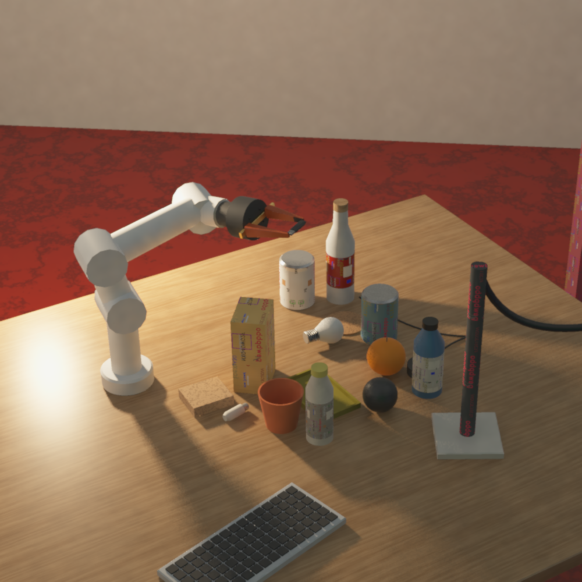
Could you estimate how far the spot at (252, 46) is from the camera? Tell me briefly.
It's 4.68 metres away.
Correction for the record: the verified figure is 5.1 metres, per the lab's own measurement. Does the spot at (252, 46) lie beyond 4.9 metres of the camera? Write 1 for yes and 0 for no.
1
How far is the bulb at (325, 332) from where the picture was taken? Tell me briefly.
2.8 metres from the camera.
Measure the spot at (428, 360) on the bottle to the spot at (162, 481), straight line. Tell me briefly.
It comes to 0.59 metres.
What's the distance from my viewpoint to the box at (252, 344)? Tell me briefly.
That's 2.61 metres.
